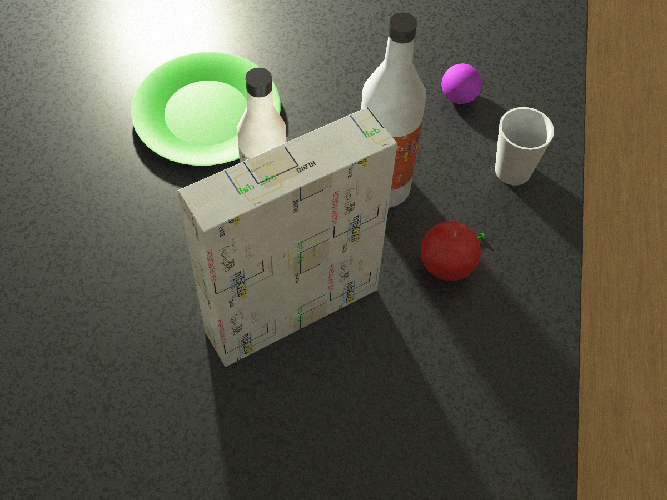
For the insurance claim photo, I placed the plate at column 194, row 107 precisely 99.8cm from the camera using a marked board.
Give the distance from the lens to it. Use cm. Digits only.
99.8
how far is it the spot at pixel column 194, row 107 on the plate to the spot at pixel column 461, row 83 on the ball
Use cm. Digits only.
28.3
